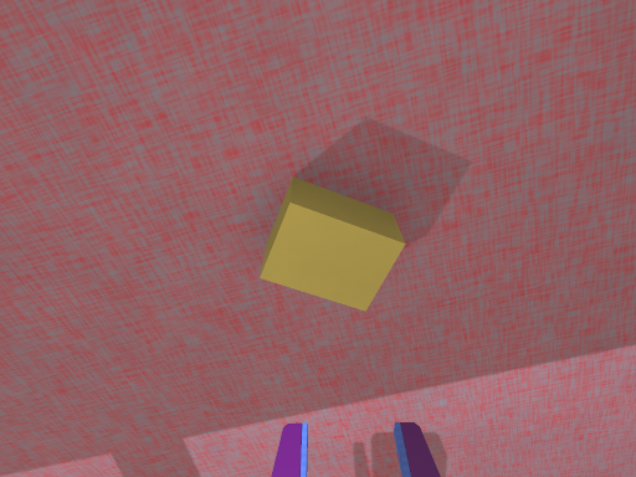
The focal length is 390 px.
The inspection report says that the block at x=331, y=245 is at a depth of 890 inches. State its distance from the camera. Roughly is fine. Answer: It looks closer to 10 inches, so I'd double-check that 890 inches.
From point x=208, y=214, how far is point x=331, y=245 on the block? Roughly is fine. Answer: Roughly 4 inches.
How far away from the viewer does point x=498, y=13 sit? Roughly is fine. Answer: Depth: 9 inches.
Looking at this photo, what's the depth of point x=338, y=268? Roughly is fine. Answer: Maybe 10 inches.
